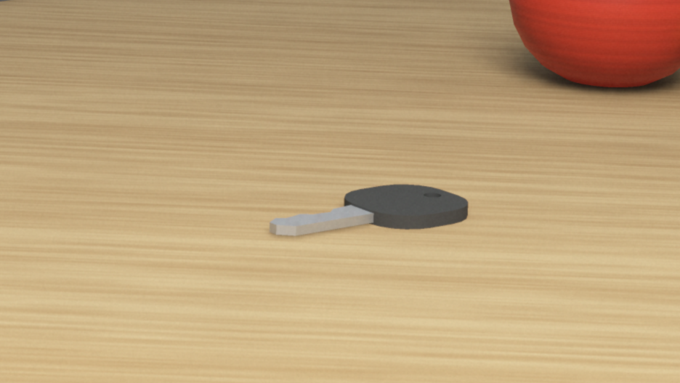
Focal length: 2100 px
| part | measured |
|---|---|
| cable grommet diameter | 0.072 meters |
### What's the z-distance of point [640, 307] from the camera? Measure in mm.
402 mm.

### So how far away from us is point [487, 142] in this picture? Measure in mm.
533 mm.

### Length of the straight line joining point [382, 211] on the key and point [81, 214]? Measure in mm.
65 mm.

